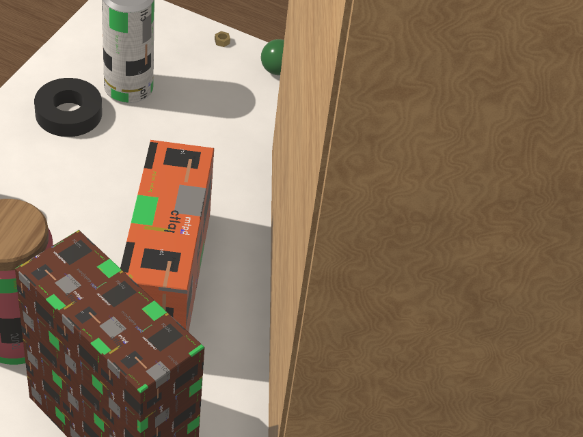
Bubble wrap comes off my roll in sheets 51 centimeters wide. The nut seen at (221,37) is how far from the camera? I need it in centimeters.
148.1
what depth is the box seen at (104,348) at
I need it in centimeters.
96.8
